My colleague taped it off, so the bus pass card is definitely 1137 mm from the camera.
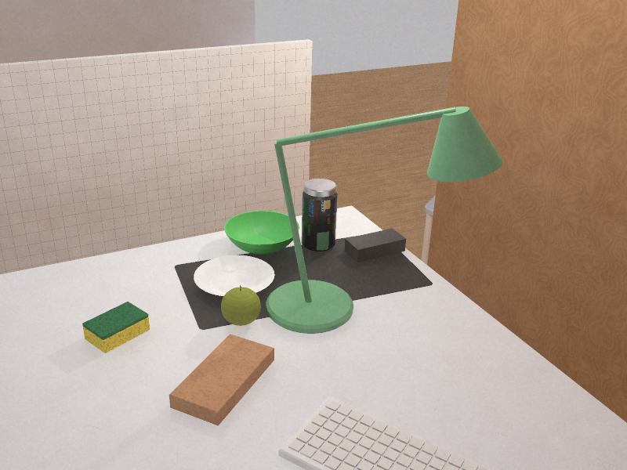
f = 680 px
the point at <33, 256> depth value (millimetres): 1591
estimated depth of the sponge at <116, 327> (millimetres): 1113
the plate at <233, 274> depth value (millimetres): 1324
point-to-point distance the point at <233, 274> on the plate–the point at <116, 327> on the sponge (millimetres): 280
